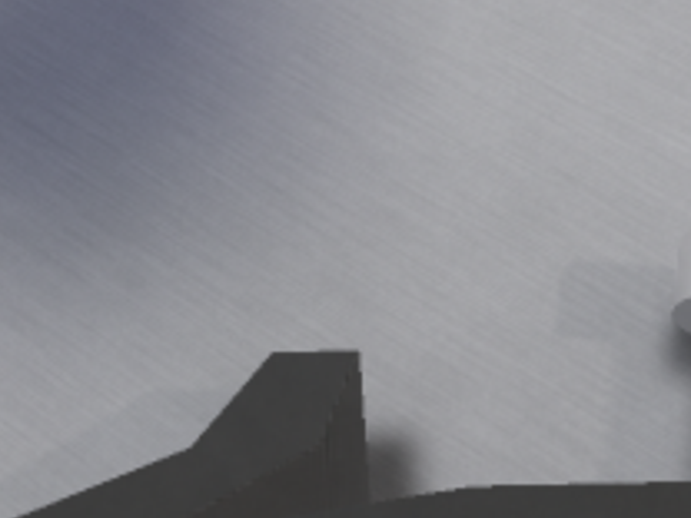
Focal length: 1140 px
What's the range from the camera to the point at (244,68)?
15.9 cm

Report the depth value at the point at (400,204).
14.6 cm

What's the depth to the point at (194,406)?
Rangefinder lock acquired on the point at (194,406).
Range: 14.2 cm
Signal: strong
14.2 cm

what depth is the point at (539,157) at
14.5 cm

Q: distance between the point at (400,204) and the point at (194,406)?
3.5 cm

